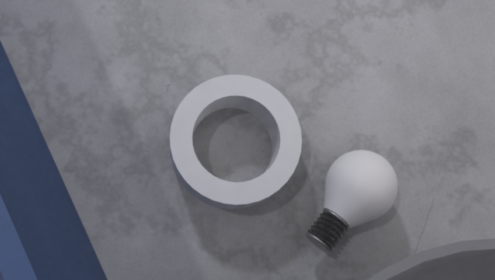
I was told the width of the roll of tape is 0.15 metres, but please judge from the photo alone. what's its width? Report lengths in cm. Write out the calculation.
Depth ≈ 22.9 cm
Edge pixels: (170, 142), (301, 142)
Span in the image = 301 - 170 = 131 px
Focal length ≈ 630 px
Real span = depth × span in the image / focal length = 22.9 × 131 / 630 = 4.8 cm
